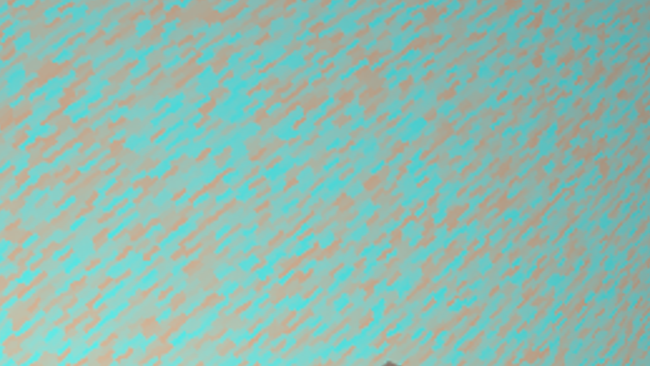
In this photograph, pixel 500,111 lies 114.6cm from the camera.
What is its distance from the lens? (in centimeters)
114.6
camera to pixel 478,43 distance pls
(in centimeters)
114.1
